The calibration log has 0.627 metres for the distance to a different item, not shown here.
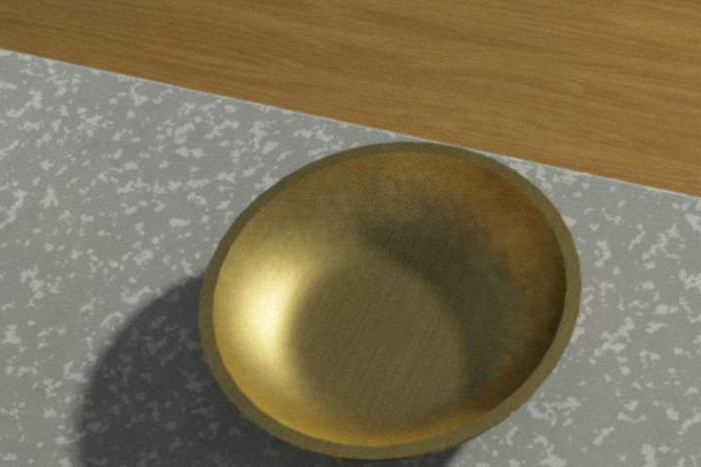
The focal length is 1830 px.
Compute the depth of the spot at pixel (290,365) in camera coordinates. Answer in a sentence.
The camera is 0.383 metres from the spot at pixel (290,365).
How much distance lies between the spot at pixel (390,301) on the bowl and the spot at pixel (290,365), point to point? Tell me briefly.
0.026 metres
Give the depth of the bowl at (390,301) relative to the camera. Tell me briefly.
Estimated at 0.389 metres.
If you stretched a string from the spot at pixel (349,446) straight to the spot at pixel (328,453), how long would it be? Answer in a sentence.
It's about 0.004 metres.
